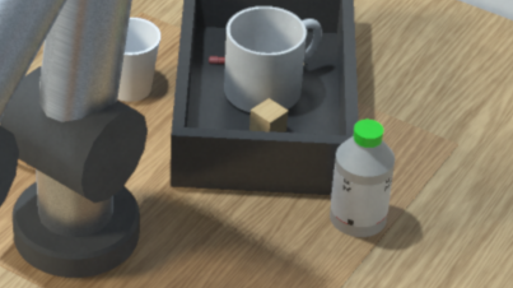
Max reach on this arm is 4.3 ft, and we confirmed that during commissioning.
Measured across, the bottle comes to 0.2 ft.
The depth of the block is 6 ft.
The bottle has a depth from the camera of 5.5 ft.
